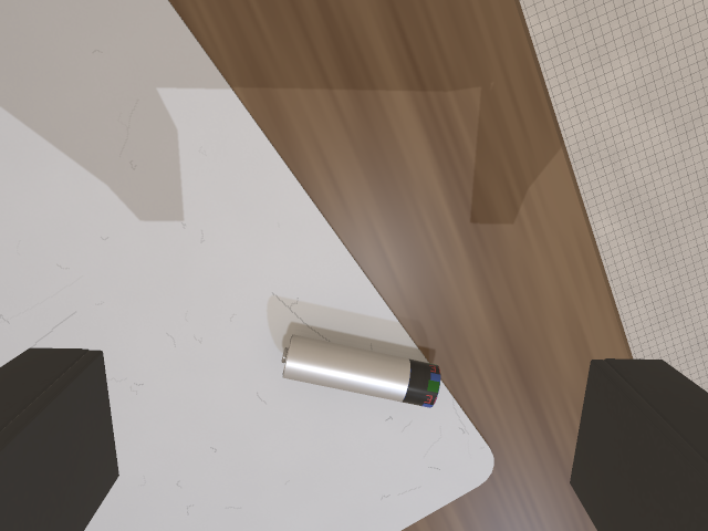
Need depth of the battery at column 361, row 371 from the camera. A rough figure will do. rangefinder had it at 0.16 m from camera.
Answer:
0.16 m
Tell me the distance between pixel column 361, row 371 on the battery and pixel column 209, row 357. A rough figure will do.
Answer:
~0.05 m
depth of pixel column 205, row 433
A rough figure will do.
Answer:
~0.18 m
